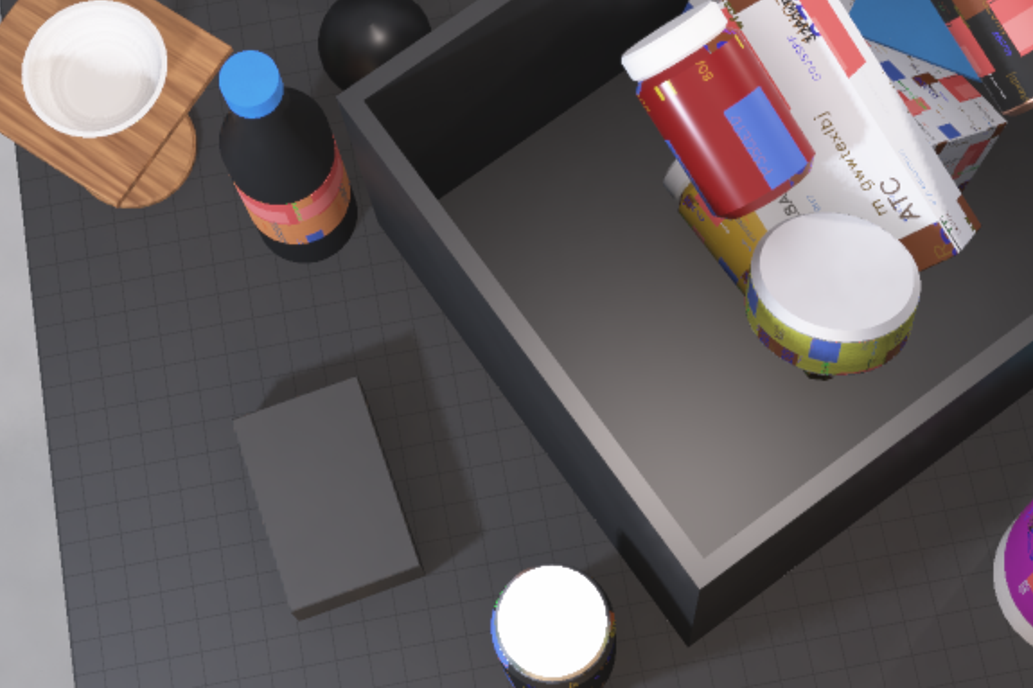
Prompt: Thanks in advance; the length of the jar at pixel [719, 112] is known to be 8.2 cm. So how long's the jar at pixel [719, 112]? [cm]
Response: 8.2 cm

